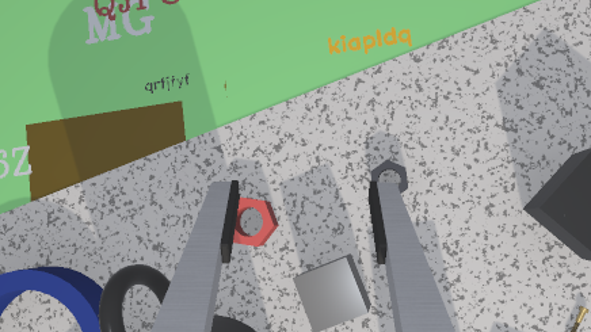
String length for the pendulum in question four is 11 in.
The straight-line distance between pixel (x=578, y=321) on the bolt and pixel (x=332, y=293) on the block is 5 in.
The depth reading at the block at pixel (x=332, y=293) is 12 in.
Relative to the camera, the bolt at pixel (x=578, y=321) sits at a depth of 12 in.
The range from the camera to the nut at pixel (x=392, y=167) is 13 in.
